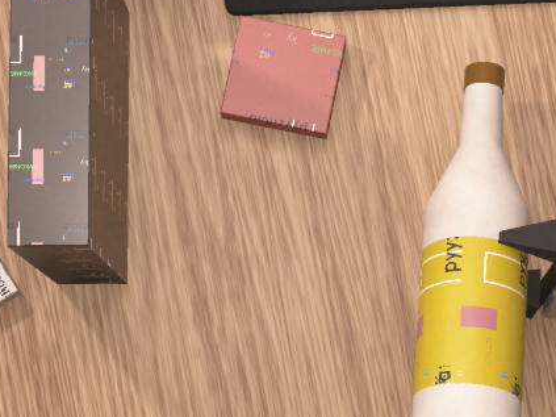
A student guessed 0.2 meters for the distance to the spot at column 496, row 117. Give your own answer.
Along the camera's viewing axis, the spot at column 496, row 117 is 1.8 meters out.
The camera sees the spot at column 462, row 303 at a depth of 1.8 meters.
